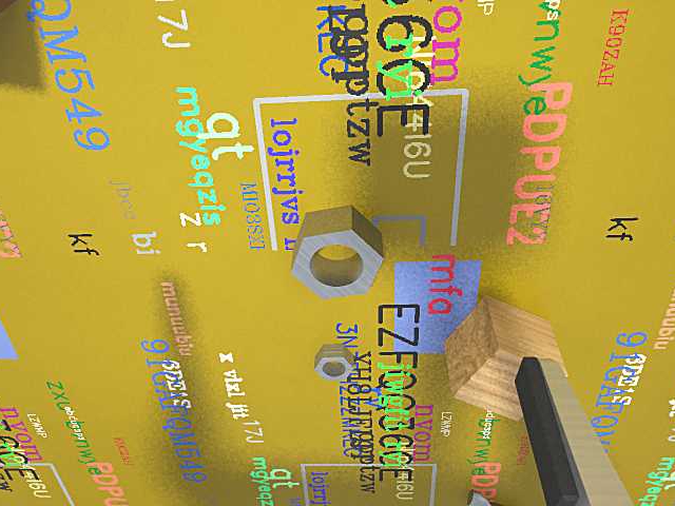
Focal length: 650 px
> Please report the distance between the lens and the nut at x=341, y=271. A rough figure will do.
8 inches.
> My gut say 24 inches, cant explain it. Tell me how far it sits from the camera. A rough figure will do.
8 inches.
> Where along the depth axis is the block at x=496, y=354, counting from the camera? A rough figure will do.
8 inches.
